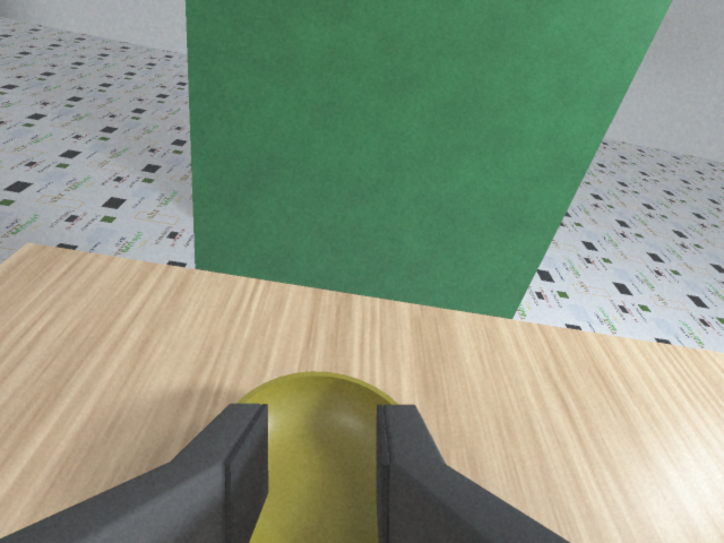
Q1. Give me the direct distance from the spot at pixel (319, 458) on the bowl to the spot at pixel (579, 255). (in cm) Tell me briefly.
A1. approx 237.6 cm

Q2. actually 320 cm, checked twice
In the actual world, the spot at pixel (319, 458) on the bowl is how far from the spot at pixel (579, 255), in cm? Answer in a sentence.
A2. I get 320 cm.

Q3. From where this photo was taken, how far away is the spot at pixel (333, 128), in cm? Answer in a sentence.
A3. The camera is 82.9 cm from the spot at pixel (333, 128).

